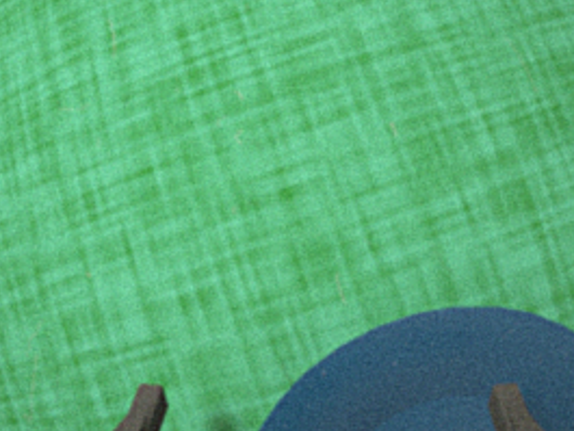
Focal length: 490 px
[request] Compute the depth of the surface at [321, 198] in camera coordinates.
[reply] About 194 millimetres
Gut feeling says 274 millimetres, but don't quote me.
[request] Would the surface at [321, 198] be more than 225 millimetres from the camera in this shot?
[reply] No
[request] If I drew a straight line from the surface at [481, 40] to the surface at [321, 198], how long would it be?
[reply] About 101 millimetres
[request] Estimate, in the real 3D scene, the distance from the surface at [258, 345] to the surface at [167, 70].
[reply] About 124 millimetres
